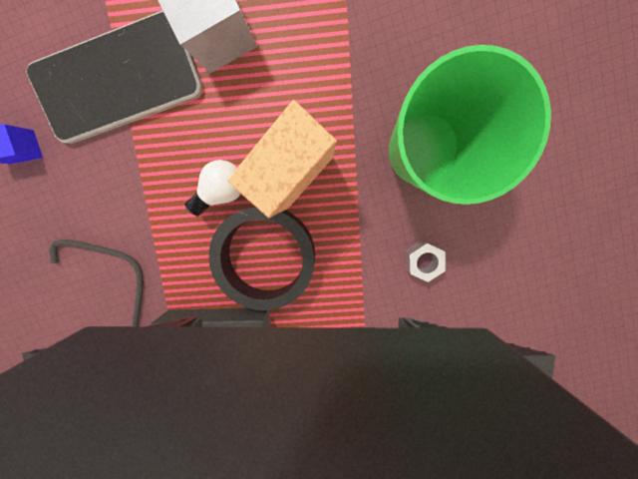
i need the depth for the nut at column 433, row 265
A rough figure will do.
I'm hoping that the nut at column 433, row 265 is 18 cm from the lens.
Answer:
About 26 cm from the camera.
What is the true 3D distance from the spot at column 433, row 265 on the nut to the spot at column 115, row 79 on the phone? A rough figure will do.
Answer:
That's roughly 33 cm.
